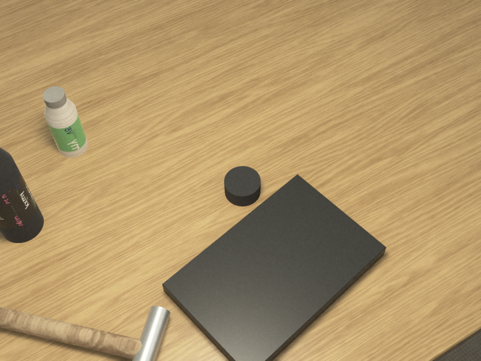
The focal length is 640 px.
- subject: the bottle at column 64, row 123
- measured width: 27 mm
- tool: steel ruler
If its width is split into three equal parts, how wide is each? 9 mm
